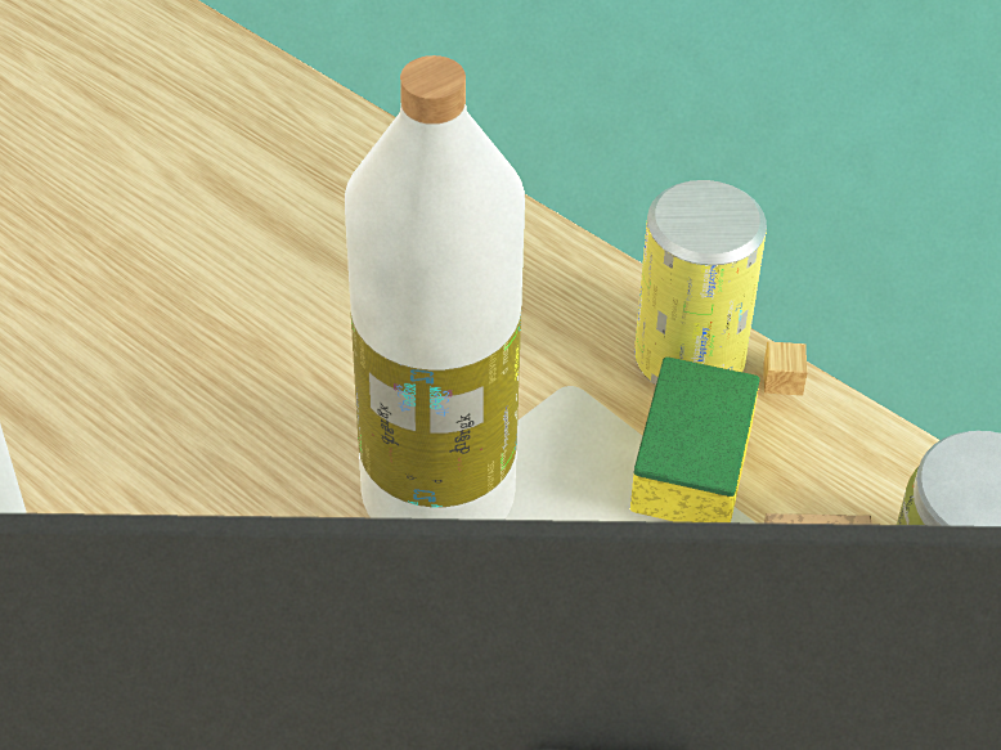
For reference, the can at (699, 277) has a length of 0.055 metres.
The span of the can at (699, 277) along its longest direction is 0.055 metres.
